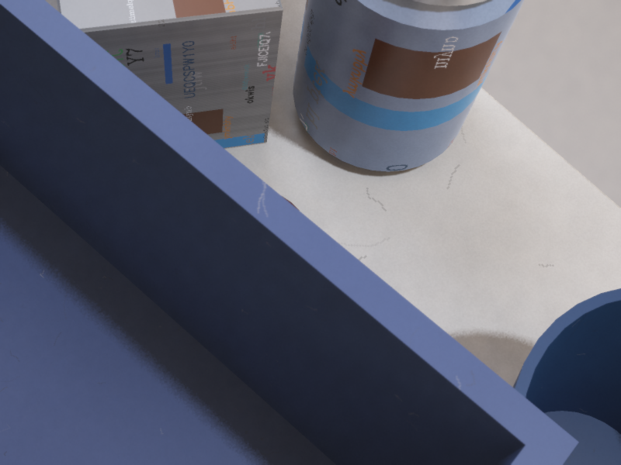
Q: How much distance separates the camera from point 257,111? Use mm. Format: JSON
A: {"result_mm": 306}
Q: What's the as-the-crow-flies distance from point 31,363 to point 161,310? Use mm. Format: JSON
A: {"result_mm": 43}
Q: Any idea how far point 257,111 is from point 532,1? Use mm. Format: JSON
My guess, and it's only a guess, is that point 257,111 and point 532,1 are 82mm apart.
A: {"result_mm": 1060}
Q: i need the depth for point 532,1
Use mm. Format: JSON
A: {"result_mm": 1272}
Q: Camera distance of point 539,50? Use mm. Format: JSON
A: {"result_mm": 1238}
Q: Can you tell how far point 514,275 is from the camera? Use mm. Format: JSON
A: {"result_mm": 315}
